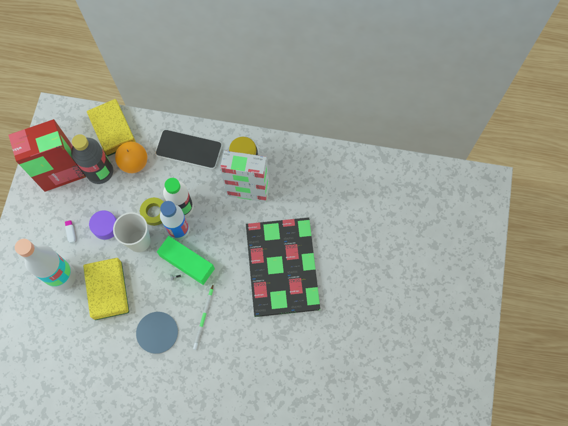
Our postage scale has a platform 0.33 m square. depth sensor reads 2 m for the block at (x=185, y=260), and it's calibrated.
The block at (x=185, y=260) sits 2 m from the camera.
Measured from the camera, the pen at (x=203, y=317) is 1.99 m away.
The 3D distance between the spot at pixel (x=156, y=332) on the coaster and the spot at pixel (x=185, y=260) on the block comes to 0.21 m.
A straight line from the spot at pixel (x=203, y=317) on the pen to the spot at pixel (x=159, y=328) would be 0.13 m long.
